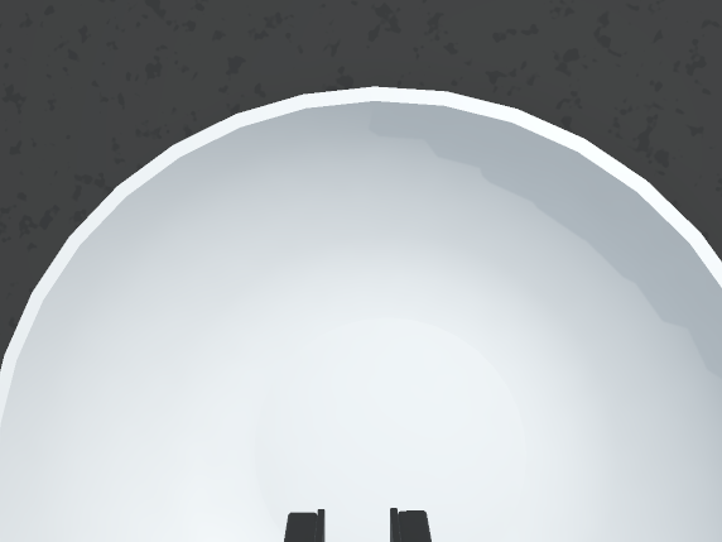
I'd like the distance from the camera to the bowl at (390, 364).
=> It's roughly 212 millimetres from the lens.
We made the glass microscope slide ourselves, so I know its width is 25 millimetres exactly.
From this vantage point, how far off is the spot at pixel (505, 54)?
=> It's about 213 millimetres away.
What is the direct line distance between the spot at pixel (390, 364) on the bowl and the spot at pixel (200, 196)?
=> approx 66 millimetres
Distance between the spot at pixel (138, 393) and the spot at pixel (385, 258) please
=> It comes to 71 millimetres.
